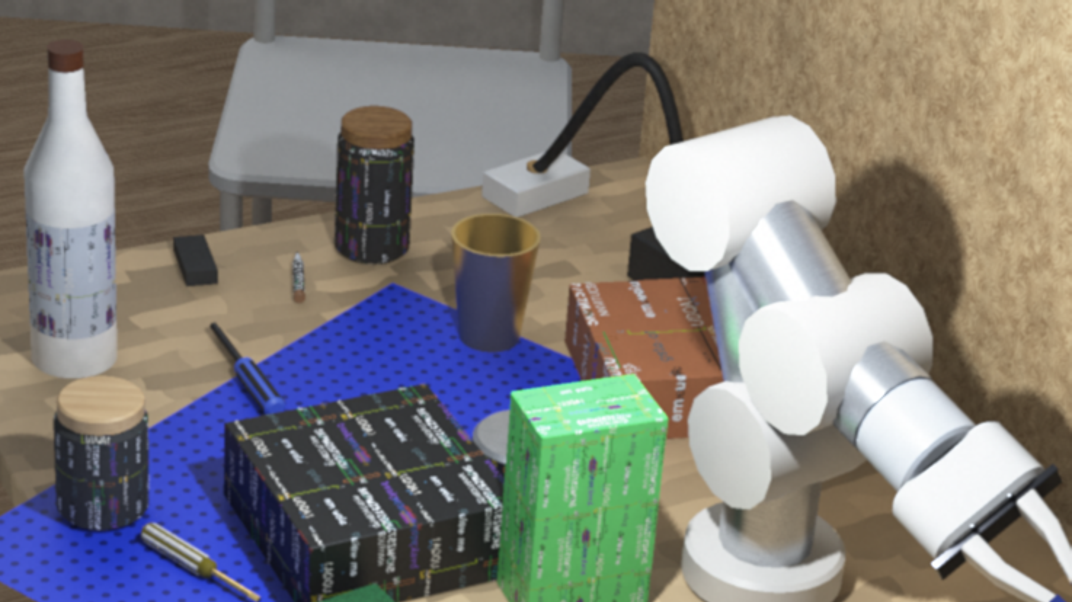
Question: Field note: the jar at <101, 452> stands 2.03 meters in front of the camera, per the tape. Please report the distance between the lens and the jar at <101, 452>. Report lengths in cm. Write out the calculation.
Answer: Distance from the camera = 203.0 cm (as stated)
So the depth is 203.0 cm.
